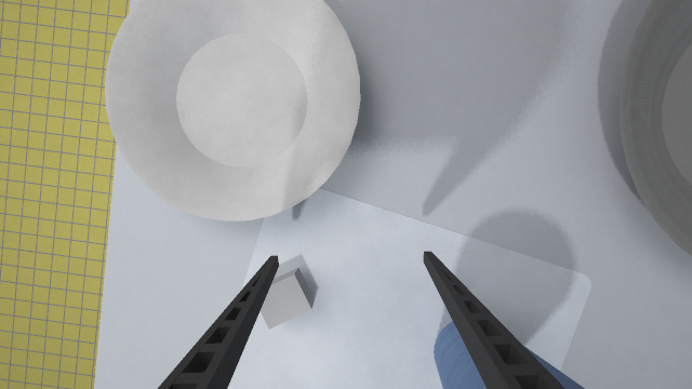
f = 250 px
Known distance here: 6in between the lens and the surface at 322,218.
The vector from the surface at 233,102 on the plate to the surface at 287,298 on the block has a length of 5in.
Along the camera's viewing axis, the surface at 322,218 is 6in out.
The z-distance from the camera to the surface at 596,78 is 6in.
